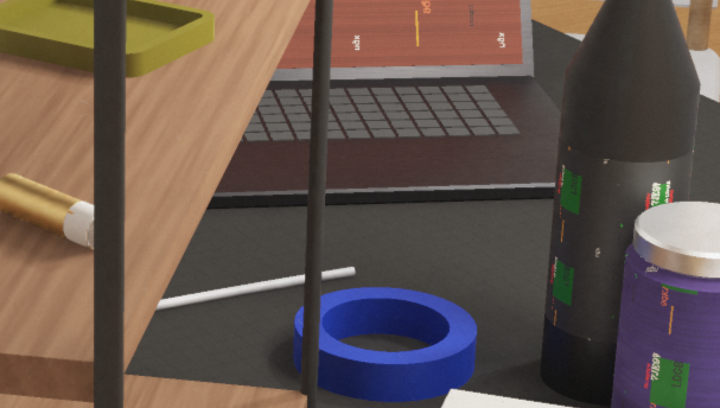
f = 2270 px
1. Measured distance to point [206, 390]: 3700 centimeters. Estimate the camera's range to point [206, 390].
That 3700 centimeters doesn't fit this picture. I'd estimate 127.2 centimeters.
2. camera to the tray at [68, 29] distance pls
101.3 centimeters.
